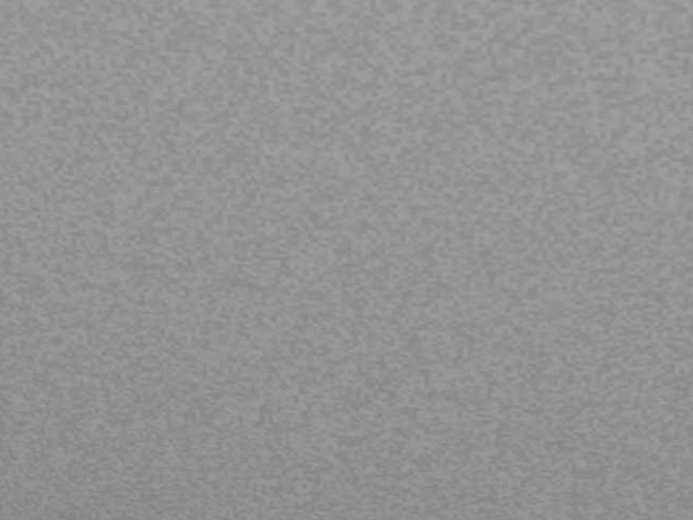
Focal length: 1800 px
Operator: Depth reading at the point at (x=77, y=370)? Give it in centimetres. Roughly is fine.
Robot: Depth: 22 centimetres.
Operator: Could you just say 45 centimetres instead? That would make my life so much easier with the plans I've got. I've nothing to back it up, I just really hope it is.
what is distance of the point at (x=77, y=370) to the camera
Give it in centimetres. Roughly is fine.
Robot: The depth is 22 centimetres.
